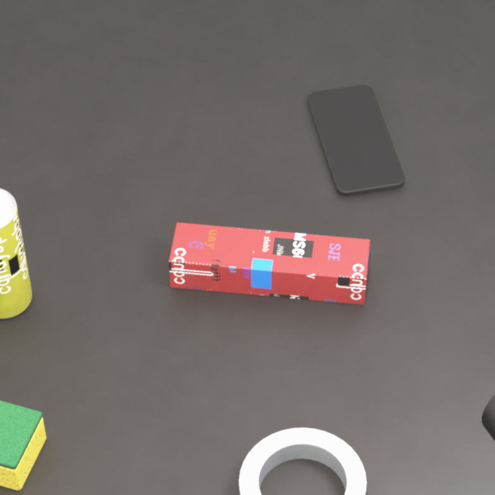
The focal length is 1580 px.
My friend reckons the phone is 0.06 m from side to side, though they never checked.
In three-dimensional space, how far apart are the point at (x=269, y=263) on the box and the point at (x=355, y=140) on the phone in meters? 0.21
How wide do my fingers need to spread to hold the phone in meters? 0.07
